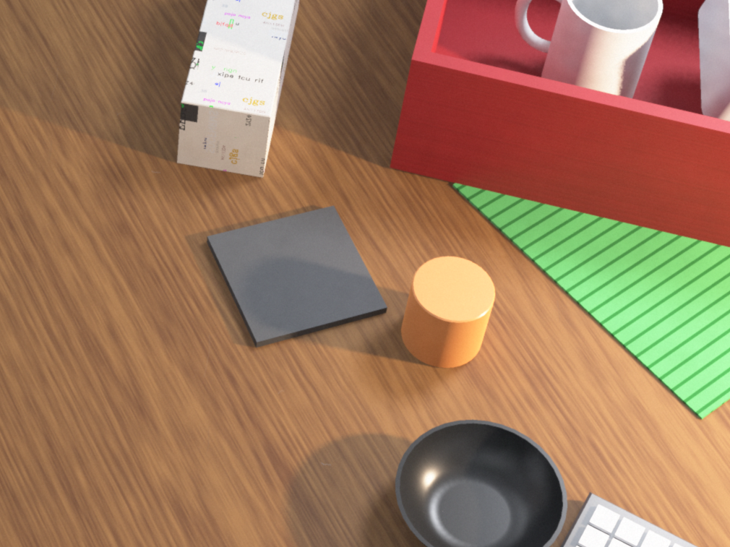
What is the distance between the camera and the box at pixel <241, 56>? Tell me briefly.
Looks like 140cm.

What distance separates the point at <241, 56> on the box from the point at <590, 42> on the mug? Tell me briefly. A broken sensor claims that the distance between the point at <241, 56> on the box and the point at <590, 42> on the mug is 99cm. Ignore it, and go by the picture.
~27cm

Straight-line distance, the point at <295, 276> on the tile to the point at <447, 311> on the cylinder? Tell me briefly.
Somewhere around 13cm.

